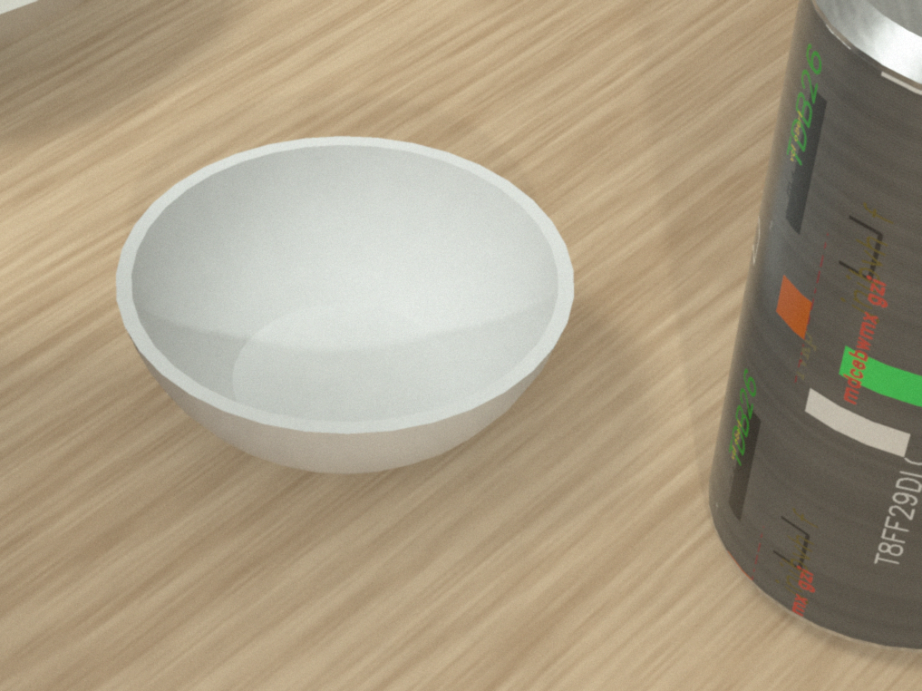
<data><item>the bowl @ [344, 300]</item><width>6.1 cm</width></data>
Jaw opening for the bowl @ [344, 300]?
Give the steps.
Physical size ≈ 6.1 cm (from the question)
So the width is 6.1 cm.
